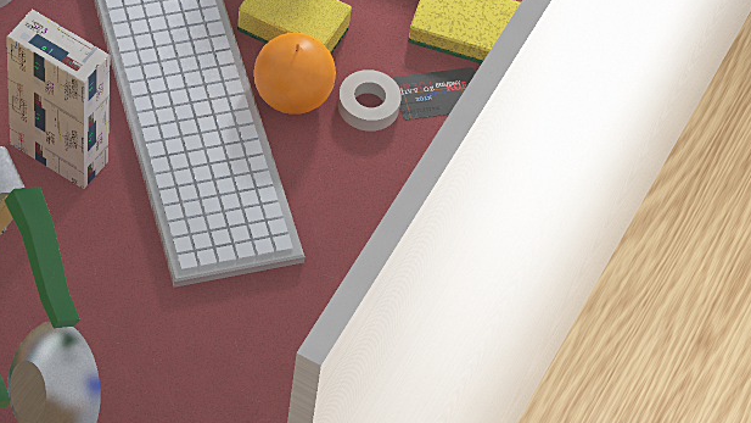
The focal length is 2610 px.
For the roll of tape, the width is 0.06 m.
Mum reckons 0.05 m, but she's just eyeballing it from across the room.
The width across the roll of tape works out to 0.06 m.
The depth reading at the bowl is 2 m.
